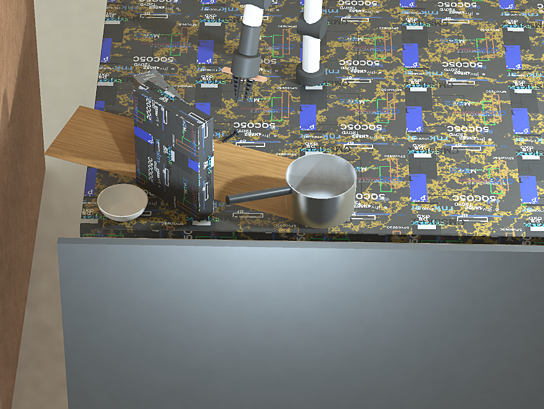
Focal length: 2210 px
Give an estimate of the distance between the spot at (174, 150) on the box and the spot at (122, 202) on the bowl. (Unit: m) 0.22 m.
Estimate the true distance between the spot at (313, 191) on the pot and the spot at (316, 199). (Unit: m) 0.16 m.
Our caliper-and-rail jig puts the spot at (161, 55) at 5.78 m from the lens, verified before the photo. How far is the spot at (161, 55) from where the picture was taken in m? 5.78 m.
